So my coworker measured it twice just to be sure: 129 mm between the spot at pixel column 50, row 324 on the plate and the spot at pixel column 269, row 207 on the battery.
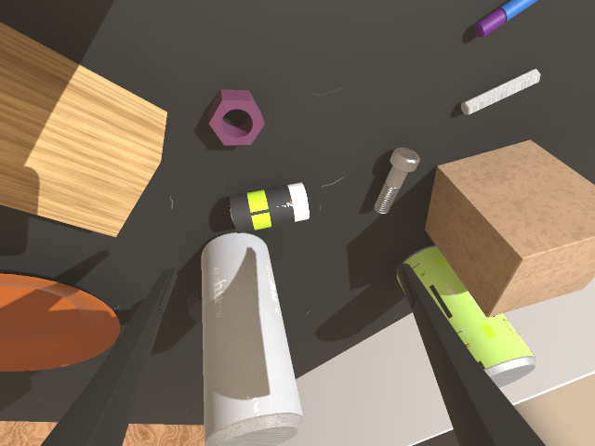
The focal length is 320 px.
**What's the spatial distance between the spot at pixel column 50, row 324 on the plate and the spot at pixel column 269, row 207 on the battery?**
129 mm

